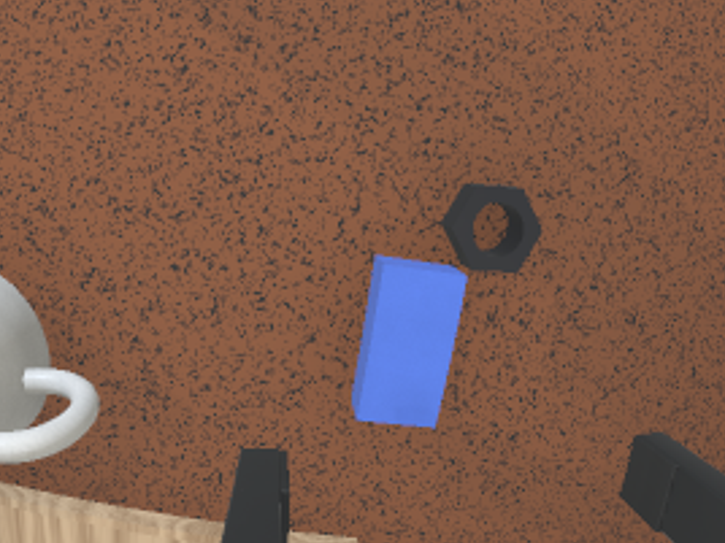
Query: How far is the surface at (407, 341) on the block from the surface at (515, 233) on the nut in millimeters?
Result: My estimate is 61 mm.
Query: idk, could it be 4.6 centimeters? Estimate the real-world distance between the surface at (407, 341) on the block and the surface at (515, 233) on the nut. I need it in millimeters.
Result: 61 mm
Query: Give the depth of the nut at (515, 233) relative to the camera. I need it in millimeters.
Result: Its depth is about 228 mm.
